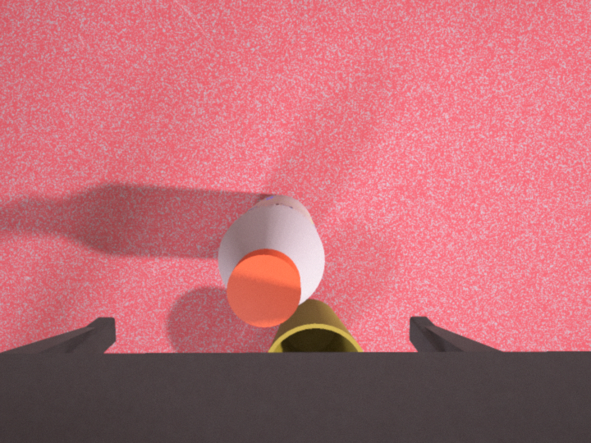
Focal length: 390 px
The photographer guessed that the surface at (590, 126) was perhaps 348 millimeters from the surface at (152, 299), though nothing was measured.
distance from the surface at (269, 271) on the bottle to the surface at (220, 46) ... 236 millimeters
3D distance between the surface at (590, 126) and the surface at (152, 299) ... 405 millimeters
